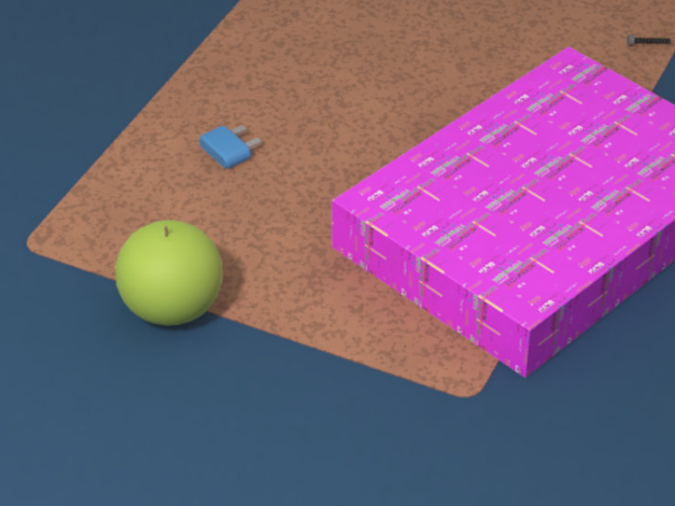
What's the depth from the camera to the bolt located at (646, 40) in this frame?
178cm
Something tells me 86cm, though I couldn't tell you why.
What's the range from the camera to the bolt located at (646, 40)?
178cm
